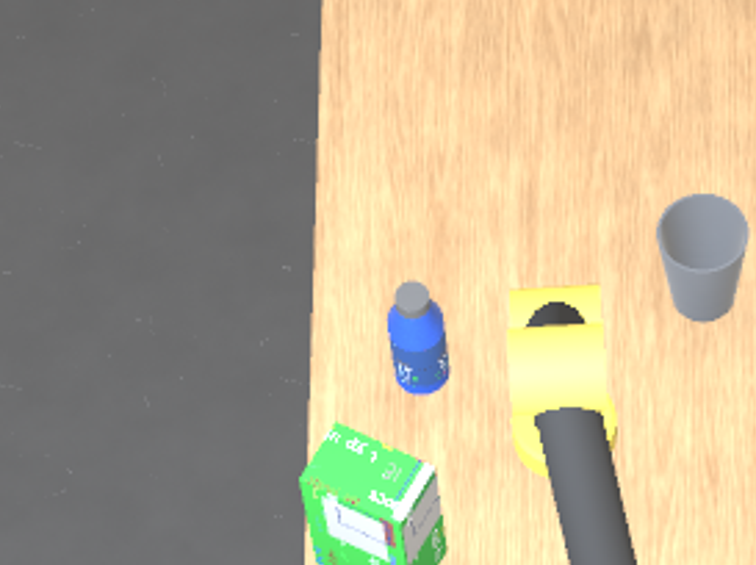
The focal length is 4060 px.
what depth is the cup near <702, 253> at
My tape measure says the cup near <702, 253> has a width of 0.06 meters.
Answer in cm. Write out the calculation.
True span = 6.0 cm (from the question)
Opposite edges: (663, 257), (743, 257)
Apparent span = 743 - 663 = 80 px
Depth = focal length * true span / apparent span = 4060 * 6.0 / 80 = 304.5 cm
